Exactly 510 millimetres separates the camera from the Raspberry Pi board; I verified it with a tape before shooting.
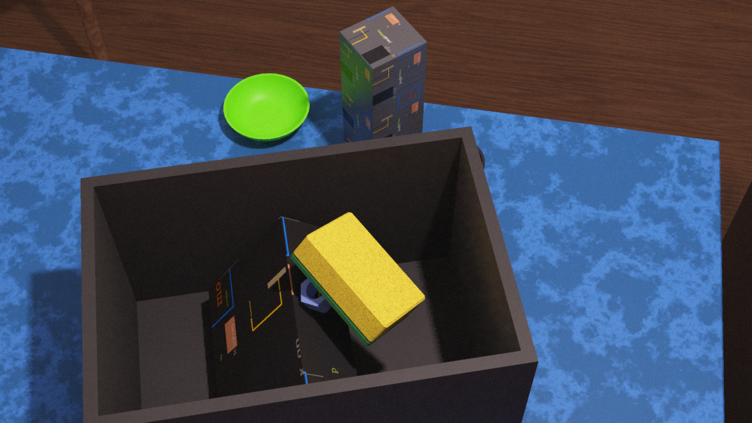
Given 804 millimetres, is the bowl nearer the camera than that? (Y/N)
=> N
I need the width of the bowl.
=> ~106 millimetres
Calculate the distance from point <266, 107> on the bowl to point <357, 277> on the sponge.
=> ~442 millimetres
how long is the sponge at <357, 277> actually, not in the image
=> ~112 millimetres
